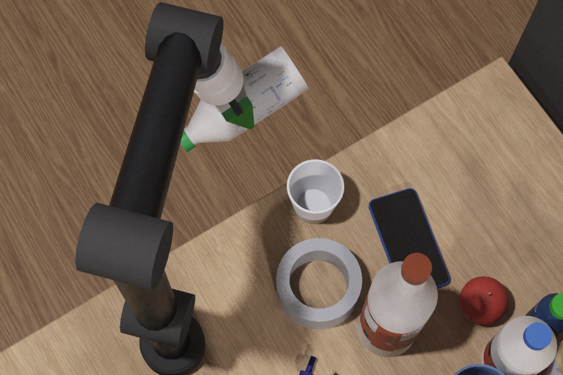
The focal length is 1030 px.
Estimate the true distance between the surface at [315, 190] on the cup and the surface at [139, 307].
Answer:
about 43.8 centimetres
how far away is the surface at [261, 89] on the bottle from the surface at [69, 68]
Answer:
about 113.6 centimetres
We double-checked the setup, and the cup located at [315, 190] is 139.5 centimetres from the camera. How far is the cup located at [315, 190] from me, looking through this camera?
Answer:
139.5 centimetres
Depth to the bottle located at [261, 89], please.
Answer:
about 131.2 centimetres
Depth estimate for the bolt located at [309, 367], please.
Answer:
about 130.6 centimetres
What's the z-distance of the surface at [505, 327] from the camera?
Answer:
about 121.7 centimetres
